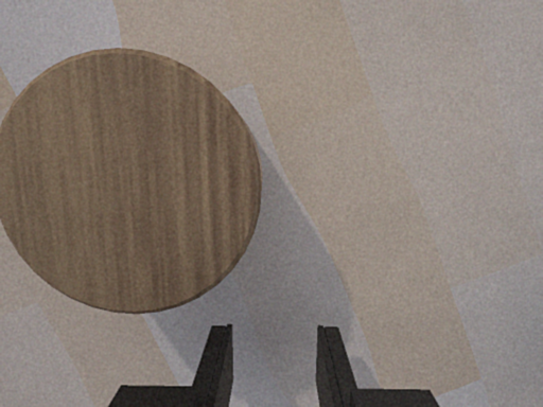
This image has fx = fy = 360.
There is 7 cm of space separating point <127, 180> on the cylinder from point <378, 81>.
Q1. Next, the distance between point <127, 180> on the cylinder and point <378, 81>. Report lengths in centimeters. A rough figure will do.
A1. I'll go with the given 7 cm.

